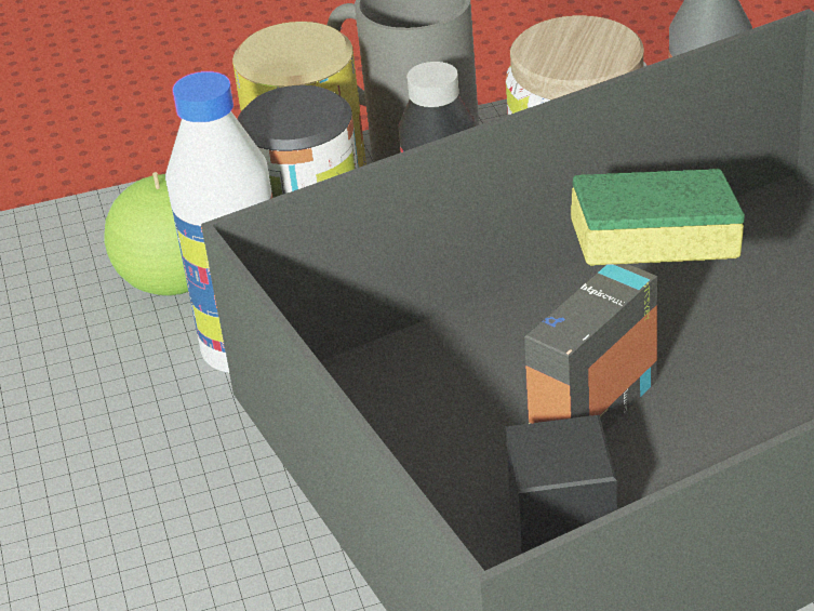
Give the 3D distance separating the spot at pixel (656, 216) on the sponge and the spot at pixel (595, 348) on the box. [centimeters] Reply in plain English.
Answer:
I'd say 8.1 cm.
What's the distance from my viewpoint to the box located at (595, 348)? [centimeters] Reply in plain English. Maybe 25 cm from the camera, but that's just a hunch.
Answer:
91.6 cm.
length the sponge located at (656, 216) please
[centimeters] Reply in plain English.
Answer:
It's 9.3 cm long.
